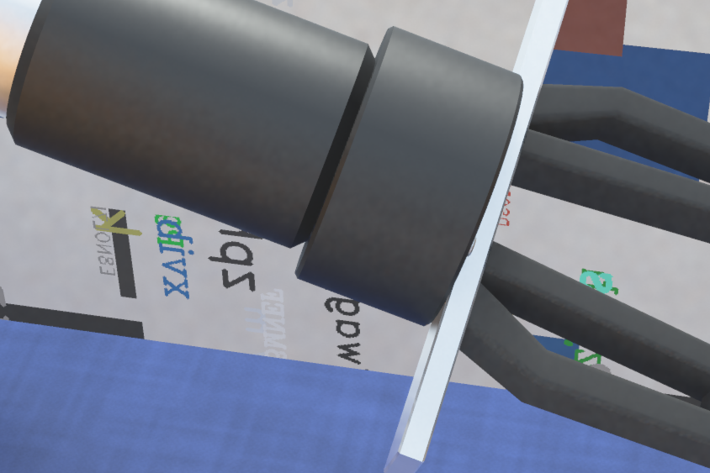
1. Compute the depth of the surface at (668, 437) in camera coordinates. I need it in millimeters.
393 millimeters
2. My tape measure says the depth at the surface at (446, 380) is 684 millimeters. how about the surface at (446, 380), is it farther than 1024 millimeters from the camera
No
